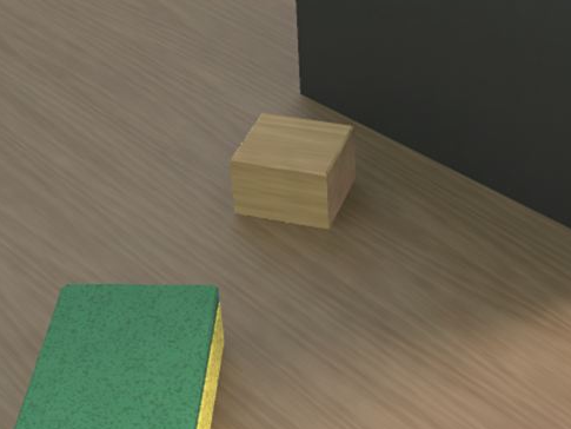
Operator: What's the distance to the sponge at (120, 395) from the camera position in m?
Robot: 0.399
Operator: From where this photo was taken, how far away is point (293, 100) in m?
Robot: 0.602
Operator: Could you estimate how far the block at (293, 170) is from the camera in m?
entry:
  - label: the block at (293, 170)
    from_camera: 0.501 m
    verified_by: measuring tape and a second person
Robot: 0.501
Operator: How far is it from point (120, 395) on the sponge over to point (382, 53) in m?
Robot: 0.222
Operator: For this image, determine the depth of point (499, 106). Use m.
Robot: 0.506
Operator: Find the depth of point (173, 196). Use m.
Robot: 0.54
